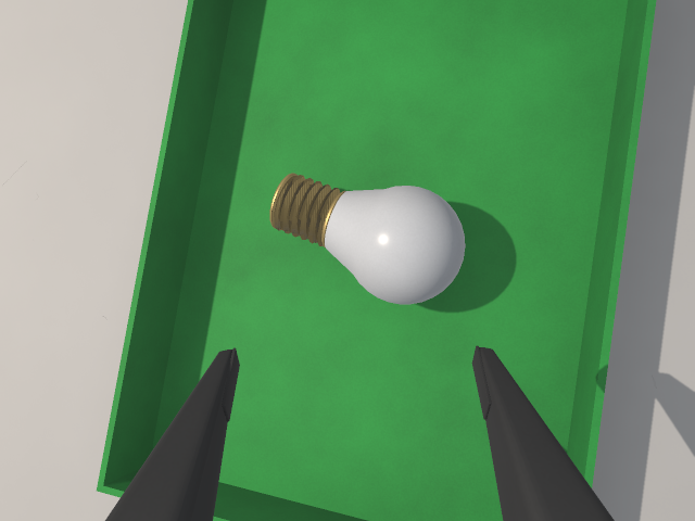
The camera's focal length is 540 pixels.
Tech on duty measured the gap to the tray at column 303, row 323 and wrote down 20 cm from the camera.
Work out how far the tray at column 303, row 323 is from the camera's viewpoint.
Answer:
20 cm
